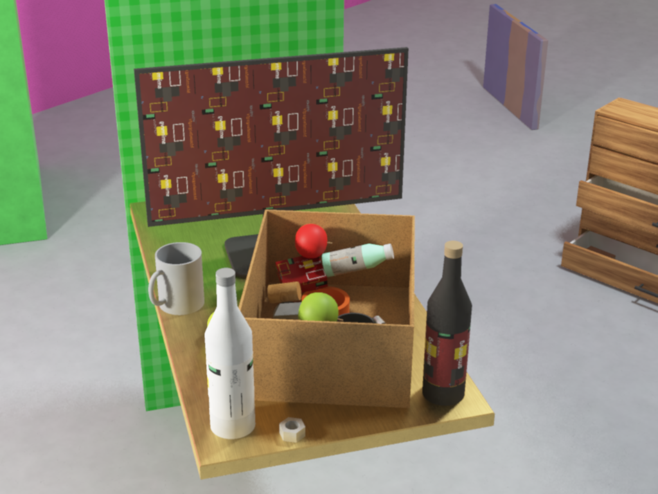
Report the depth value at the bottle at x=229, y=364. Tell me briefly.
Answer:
5.6 feet from the camera.
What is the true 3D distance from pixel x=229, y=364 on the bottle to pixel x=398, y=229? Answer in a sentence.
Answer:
I get 1.9 feet.
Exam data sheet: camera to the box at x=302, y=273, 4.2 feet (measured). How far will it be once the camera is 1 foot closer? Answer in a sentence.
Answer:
Going by the figure you gave, it's 3.2 feet.
